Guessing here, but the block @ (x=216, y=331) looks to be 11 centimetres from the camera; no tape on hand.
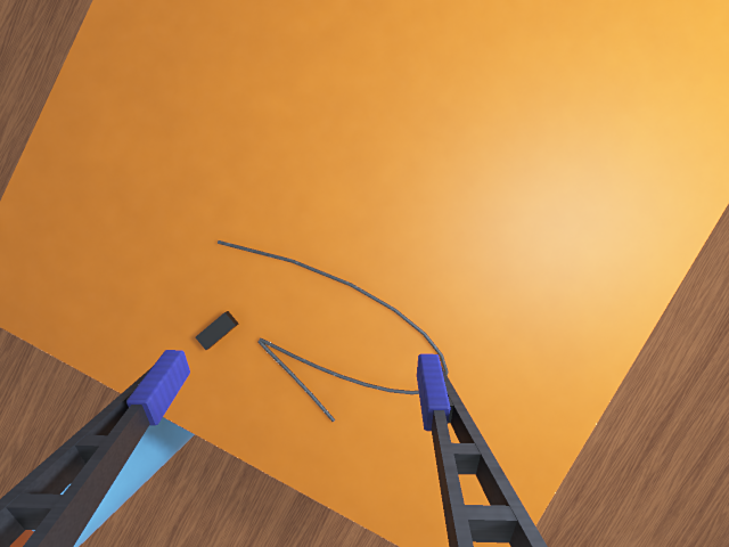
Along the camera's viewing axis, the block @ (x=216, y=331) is 39 centimetres out.
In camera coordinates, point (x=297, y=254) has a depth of 39 centimetres.
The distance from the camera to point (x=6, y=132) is 106 centimetres.
